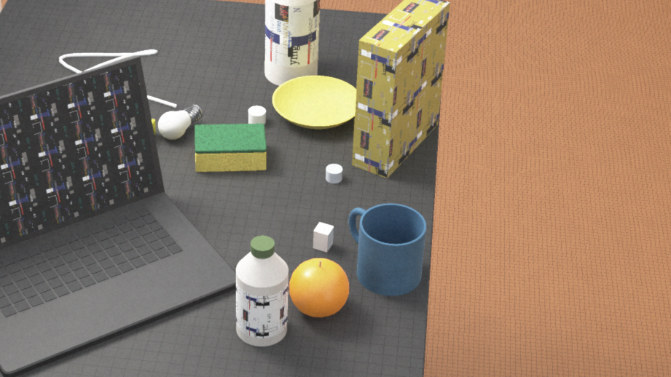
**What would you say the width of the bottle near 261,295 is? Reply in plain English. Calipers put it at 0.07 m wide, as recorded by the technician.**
0.07 m wide.

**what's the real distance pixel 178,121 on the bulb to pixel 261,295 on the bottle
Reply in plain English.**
Straight line: 0.51 m.

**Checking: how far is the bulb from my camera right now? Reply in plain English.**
It's 2.31 m away.

